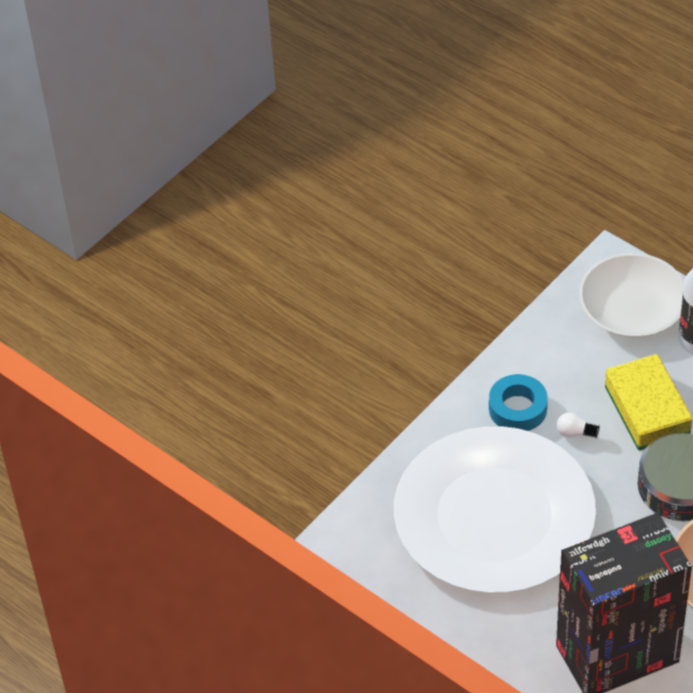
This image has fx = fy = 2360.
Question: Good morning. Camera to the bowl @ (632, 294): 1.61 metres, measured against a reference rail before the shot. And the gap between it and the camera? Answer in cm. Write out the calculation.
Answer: Depth: about 161.0 cm, as given
No estimate is needed, so the answer is 161.0 cm.
